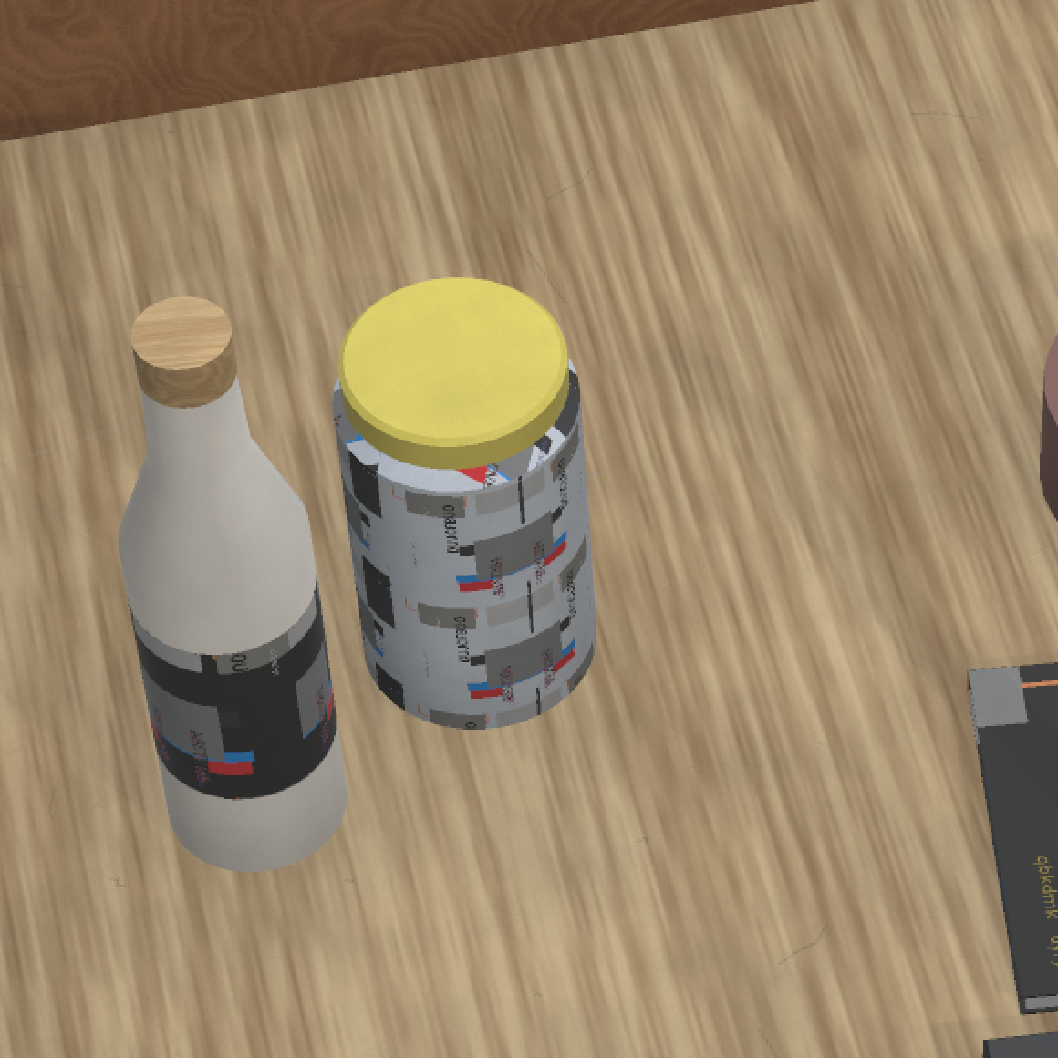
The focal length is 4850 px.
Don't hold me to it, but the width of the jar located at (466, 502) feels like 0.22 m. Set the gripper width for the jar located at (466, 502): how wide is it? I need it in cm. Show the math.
Distance ≈ 158.7 cm
Edge pixels: (348, 518), (587, 488)
Size in the image = sqrt((587 - 348)^2 + (518 - 488)^2) = 241 px
Physical size = distance * size in the image / focal length = 158.7 * 241 / 4850 = 7.9 cm
